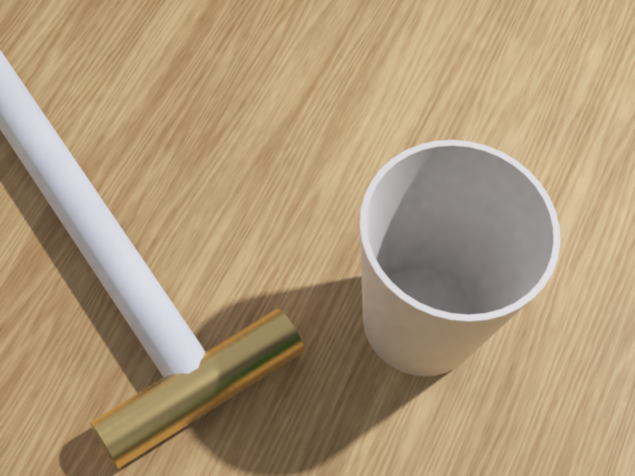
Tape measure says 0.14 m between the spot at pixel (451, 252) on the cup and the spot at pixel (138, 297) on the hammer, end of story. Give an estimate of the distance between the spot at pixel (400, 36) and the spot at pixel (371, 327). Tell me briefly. Straight line: 0.175 m.
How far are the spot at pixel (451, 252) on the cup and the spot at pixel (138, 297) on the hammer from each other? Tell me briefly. Straight line: 0.14 m.
